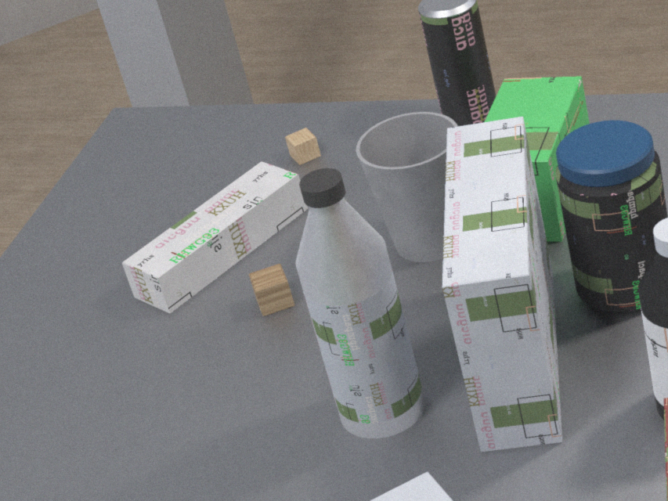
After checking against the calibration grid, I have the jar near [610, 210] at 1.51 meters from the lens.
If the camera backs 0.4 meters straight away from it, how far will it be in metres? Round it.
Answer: 1.91
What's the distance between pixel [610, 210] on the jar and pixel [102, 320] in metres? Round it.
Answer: 0.55
